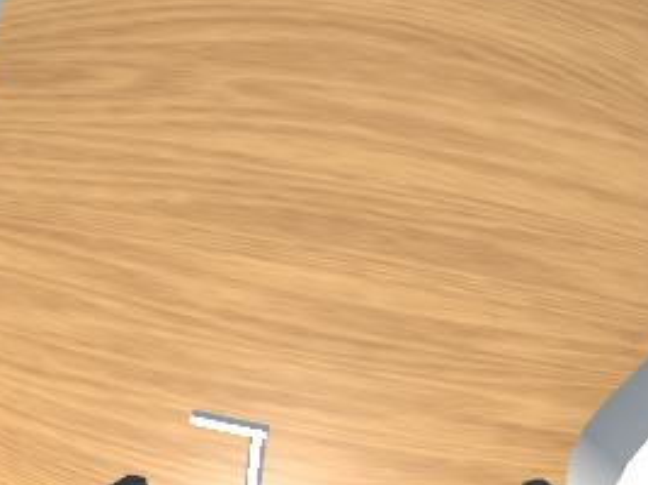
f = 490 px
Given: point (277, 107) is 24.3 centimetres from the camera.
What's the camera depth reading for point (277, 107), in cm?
24.3 centimetres.
